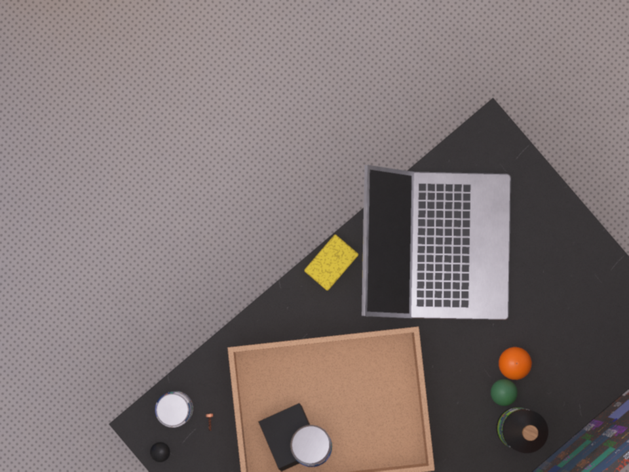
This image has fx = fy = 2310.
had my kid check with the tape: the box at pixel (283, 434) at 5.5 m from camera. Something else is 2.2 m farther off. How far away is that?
7.7 m.
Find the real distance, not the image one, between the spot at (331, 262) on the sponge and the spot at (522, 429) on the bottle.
About 0.65 m.
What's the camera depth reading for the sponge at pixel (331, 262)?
About 5.57 m.
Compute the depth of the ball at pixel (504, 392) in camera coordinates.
About 5.52 m.
